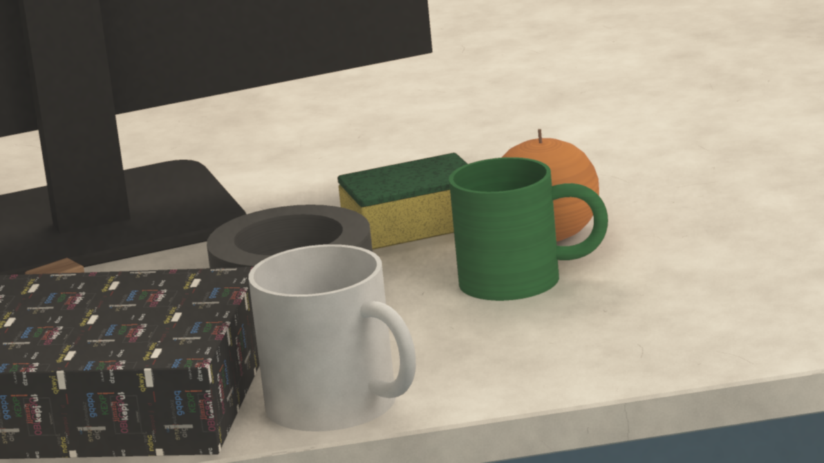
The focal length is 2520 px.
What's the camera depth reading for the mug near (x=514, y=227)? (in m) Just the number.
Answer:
1.7
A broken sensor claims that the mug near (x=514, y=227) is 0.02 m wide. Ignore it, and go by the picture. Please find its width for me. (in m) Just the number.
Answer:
0.11
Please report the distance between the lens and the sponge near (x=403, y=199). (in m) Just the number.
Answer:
1.82
